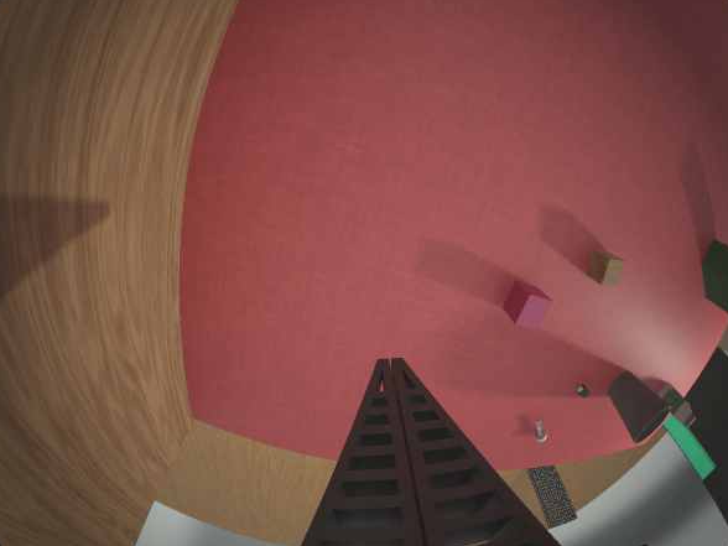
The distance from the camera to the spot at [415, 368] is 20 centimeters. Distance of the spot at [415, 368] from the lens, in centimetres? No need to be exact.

20 centimeters

